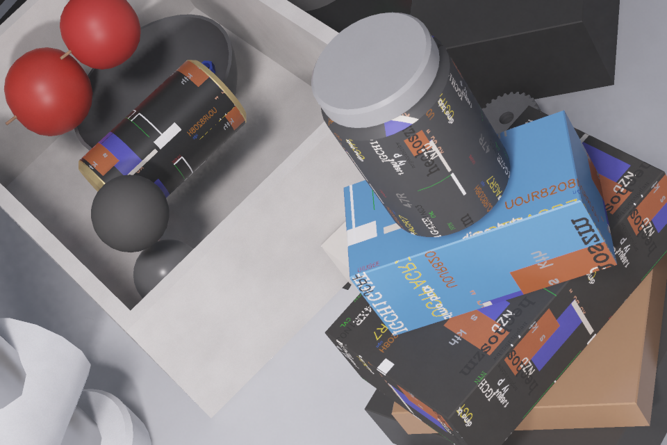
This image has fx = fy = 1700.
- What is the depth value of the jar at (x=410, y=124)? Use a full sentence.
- The z-distance from the camera to the jar at (x=410, y=124) is 34.3 inches.
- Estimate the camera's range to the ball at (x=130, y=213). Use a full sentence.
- The camera is separated from the ball at (x=130, y=213) by 47.7 inches.
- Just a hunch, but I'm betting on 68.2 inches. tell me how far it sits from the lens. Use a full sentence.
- The ball at (x=130, y=213) is at a depth of 47.7 inches.
